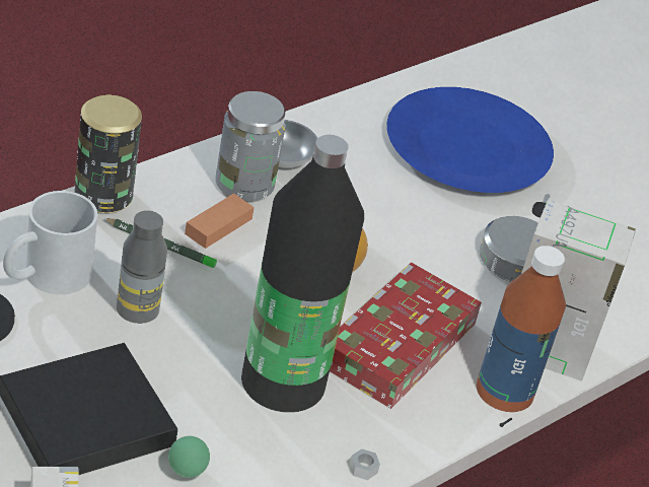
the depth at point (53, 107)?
Approx. 9.9 feet.
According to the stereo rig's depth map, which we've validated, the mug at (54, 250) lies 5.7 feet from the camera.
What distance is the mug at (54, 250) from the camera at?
5.7 feet.
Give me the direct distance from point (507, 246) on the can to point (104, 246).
Approx. 1.5 feet.
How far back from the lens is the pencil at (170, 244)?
Approx. 6.1 feet.
